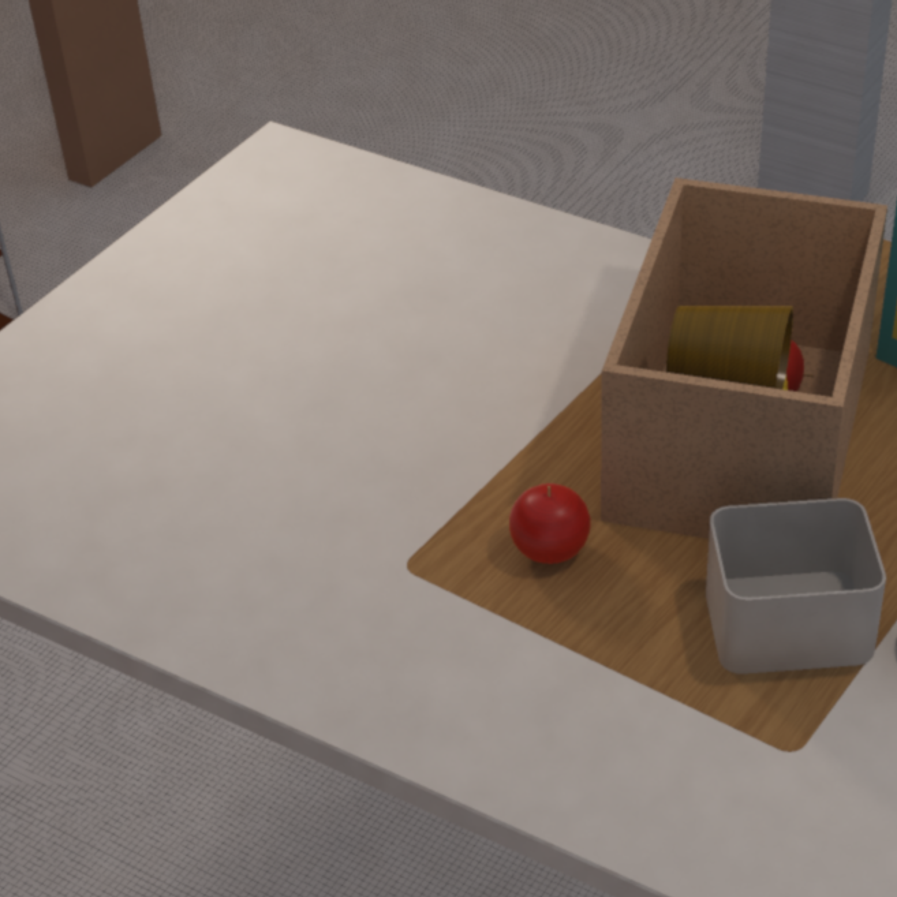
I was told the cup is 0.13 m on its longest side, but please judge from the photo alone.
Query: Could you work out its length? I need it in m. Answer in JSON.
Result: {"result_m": 0.1}
